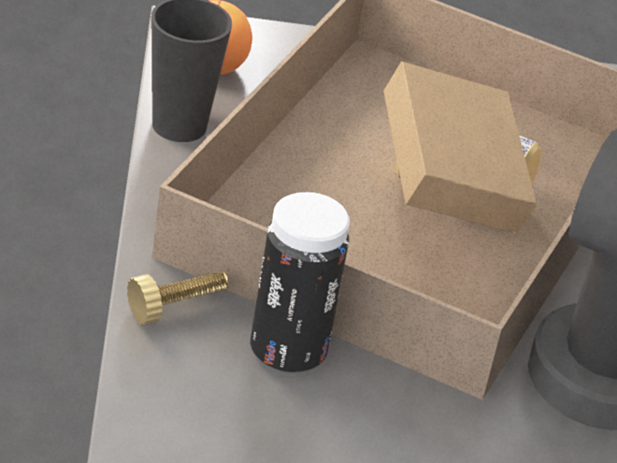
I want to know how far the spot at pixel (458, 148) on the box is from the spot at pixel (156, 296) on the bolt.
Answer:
Close to 0.3 metres.
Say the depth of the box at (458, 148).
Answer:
Around 1.7 metres.
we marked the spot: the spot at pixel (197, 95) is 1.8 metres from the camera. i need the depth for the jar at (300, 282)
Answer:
It's 1.6 metres away.
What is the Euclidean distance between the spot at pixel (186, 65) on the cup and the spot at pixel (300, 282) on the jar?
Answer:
0.3 metres
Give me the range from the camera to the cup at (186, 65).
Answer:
That's 1.8 metres.
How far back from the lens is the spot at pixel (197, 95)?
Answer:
You said it's 1.8 metres.
